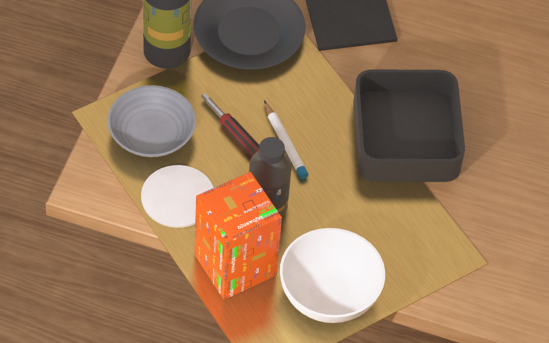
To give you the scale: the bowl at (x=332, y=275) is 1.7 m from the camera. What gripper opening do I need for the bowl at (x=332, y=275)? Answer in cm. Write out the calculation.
Distance = 170.0 cm (from the question)
Endpoints: (285, 251), (377, 297)
Apparent span = sqrt((377 - 285)^2 + (297 - 251)^2) = 103 px
Focal length: about 1990 px
True span = distance * apparent span / focal length = 170.0 * 103 / 1990 = 8.8 cm
